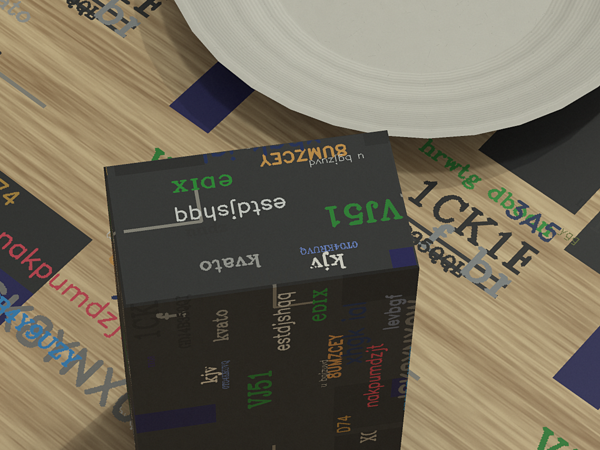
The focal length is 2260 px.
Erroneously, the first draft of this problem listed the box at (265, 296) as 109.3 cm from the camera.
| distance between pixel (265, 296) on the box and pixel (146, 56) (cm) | 27.6 |
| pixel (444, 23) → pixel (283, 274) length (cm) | 29.1 |
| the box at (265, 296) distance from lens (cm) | 76.4 |
